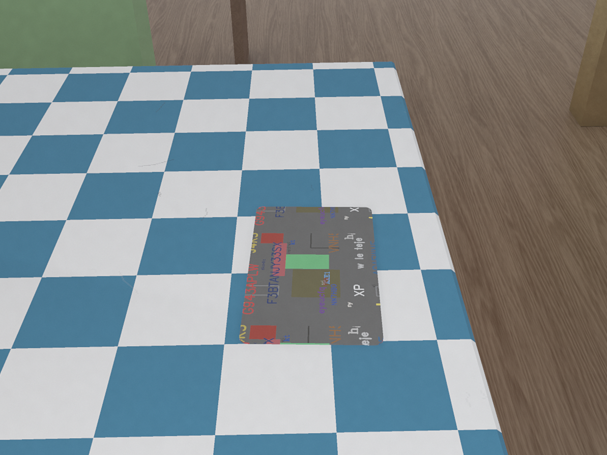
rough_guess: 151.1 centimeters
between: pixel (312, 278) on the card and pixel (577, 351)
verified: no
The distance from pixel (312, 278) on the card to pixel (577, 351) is 135.7 centimeters.
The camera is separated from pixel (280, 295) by 27.2 centimeters.
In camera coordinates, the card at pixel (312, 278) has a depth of 28 centimeters.
